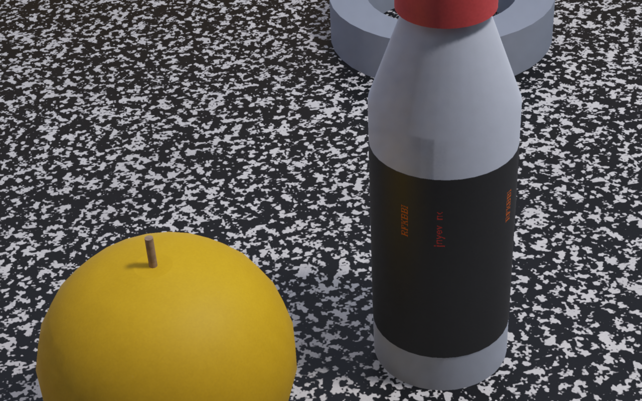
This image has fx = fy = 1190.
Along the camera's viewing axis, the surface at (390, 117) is 350mm out.
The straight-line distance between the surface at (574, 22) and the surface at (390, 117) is 295mm.
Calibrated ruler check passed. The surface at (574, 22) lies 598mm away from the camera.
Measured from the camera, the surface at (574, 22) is 598mm away.
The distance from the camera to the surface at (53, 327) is 337mm.
